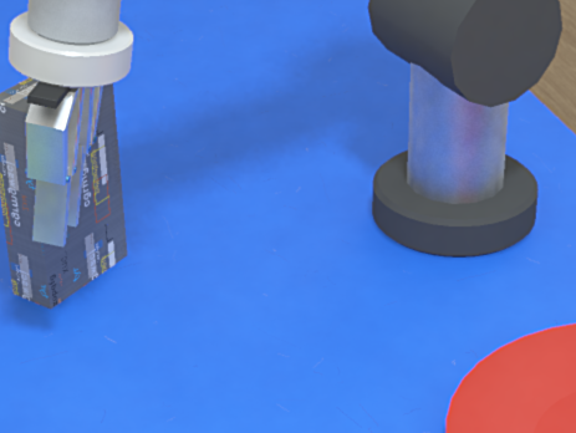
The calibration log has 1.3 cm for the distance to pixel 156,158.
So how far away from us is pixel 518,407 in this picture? About 0.981 meters from the camera.
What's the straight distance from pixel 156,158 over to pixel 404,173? I'd say 0.238 meters.
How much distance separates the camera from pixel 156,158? That 1.3 cm doesn't fit this picture. I'd estimate 1.307 meters.
